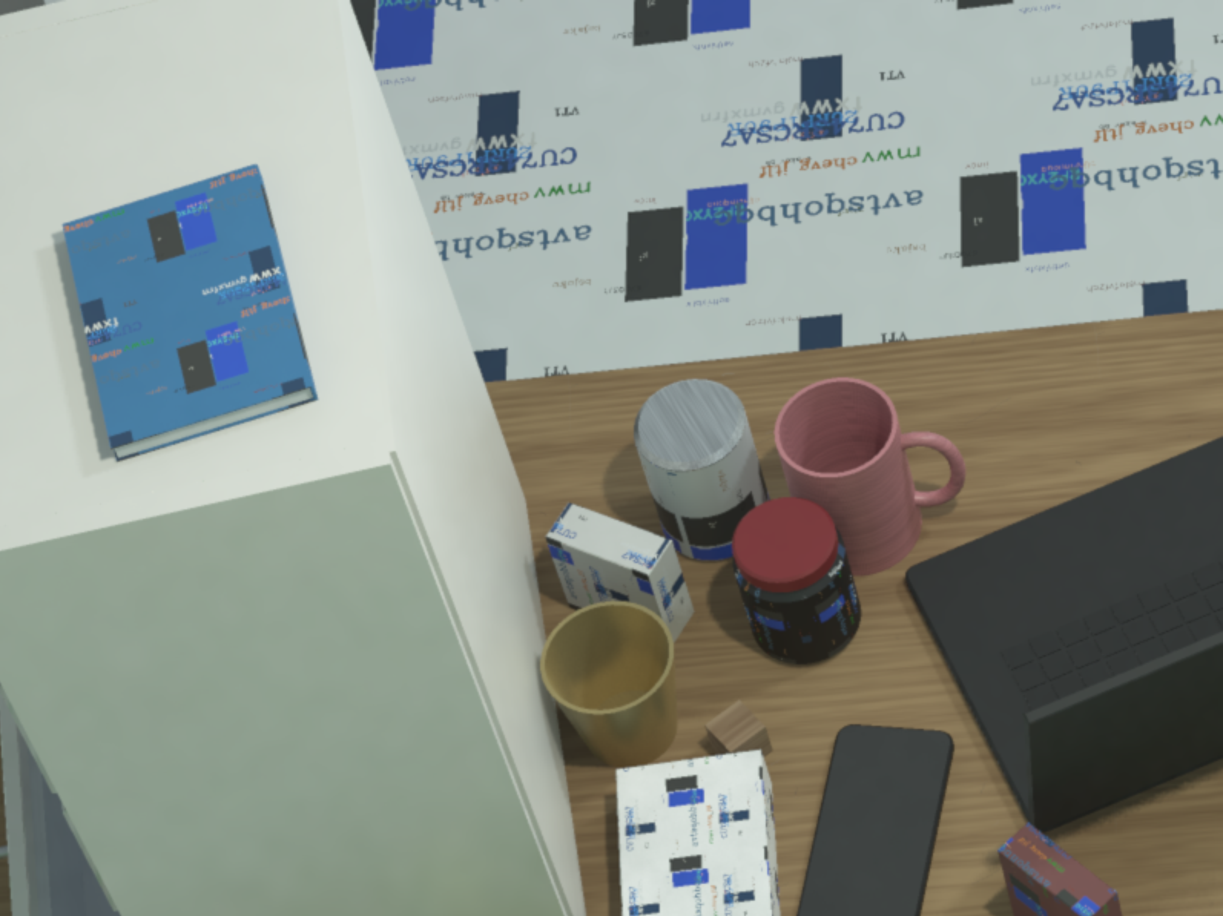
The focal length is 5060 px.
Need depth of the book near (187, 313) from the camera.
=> 2.82 m.
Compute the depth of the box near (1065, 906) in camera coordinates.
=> 3.05 m.
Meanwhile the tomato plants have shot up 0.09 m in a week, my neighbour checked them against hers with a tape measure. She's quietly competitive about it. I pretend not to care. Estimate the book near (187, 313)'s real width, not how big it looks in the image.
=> 0.12 m.
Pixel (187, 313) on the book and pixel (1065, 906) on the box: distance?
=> 0.66 m.
